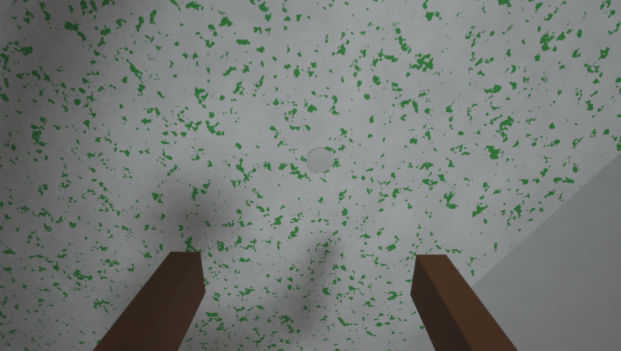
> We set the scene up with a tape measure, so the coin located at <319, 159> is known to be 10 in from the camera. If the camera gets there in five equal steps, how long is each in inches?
2 in
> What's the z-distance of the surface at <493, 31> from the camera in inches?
~8.6 in
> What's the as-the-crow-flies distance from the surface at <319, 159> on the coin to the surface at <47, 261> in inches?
~11.9 in
